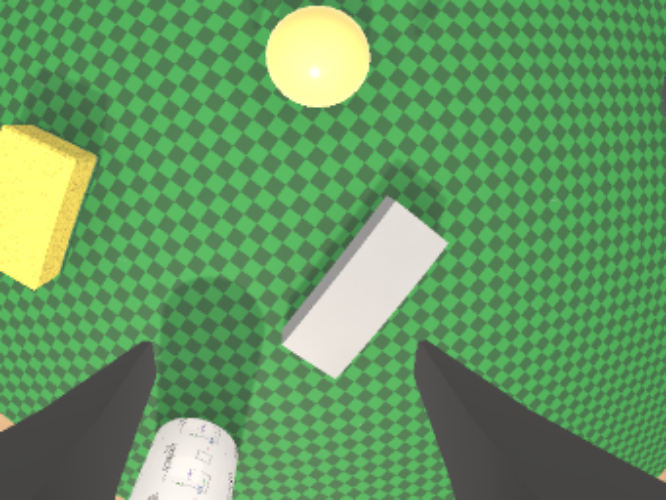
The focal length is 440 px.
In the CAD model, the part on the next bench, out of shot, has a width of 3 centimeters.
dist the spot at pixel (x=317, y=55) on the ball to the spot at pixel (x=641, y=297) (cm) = 32.9
